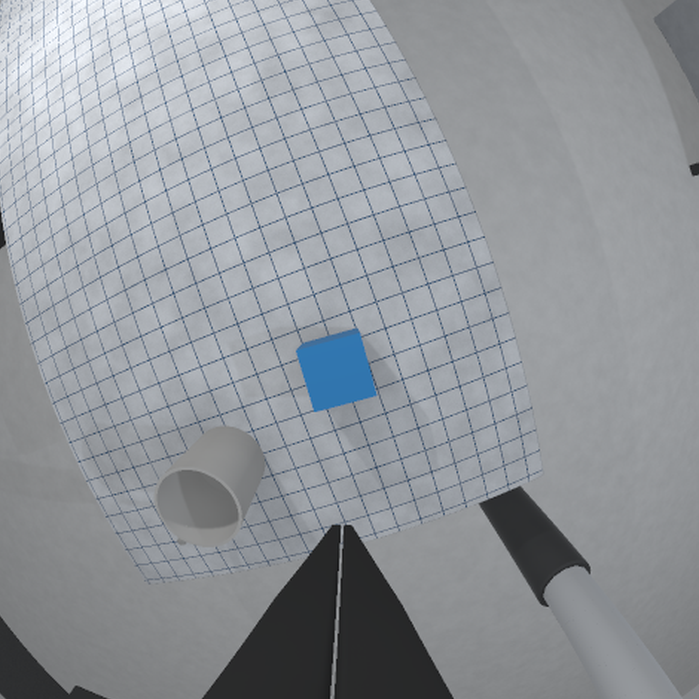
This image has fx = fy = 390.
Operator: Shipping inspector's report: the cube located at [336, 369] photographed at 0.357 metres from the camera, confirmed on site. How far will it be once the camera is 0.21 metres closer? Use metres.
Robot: 0.147
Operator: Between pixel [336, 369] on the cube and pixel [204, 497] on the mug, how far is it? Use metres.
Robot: 0.222
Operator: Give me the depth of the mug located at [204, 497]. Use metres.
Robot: 0.401
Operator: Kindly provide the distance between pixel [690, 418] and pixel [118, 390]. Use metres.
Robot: 2.066
